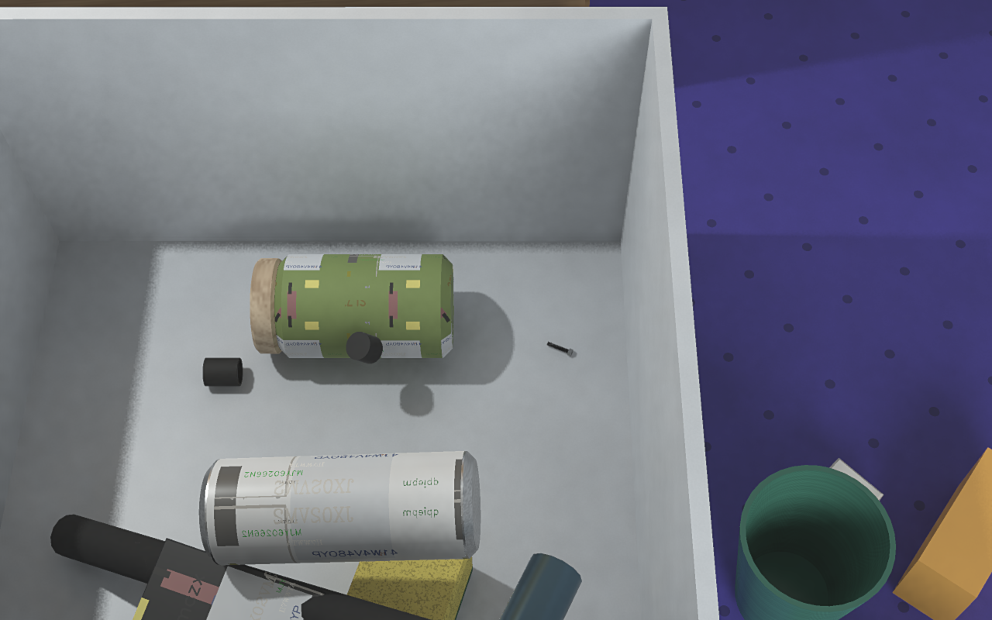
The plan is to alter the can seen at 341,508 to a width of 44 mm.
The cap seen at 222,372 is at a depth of 823 mm.
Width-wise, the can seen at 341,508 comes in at 52 mm.
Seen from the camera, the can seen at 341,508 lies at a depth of 631 mm.
